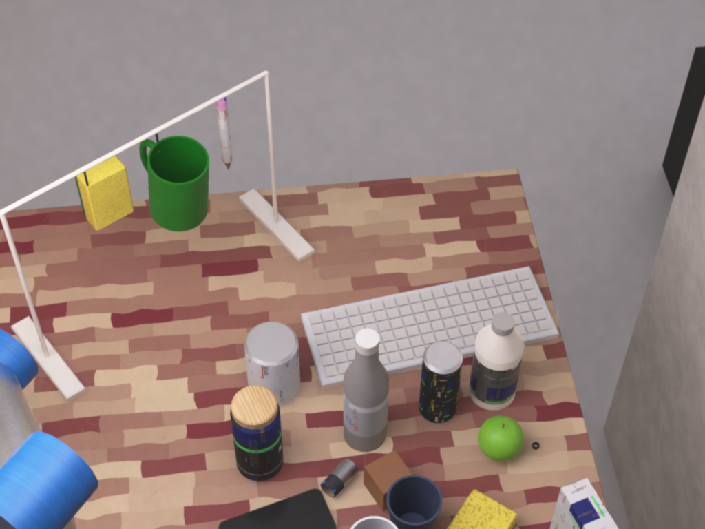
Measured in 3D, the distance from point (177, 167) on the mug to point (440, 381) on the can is 0.47 m.
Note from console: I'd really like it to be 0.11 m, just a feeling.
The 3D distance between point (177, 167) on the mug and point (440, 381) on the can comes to 0.47 m.
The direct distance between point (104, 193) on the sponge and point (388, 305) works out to 0.46 m.
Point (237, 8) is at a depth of 3.7 m.
